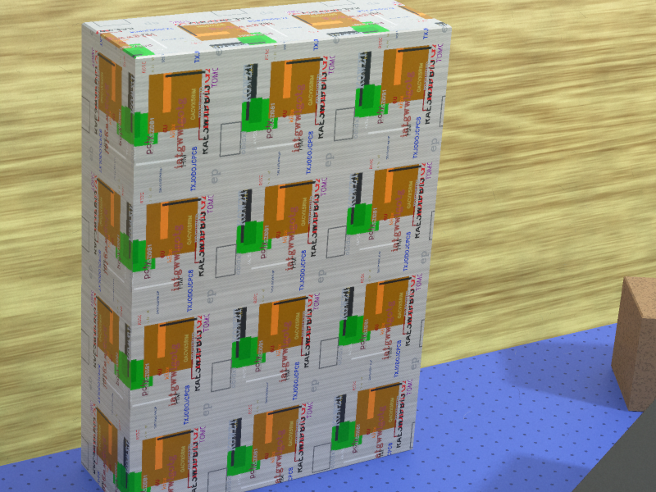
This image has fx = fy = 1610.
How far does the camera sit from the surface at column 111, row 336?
74.5 cm
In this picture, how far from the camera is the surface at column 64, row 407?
118.8 cm
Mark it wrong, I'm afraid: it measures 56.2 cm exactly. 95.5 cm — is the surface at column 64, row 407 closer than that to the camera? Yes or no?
Yes
